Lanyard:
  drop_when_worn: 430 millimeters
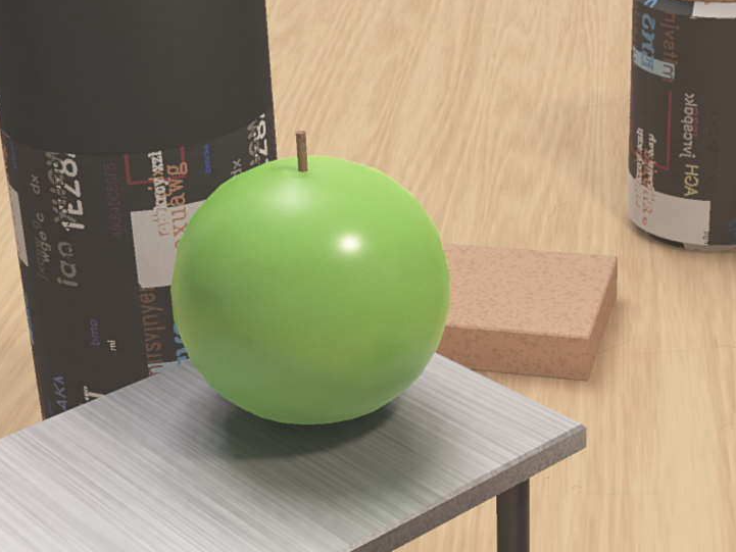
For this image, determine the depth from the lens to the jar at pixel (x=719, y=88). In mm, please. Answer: 745 millimeters
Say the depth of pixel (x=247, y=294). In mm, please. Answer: 403 millimeters
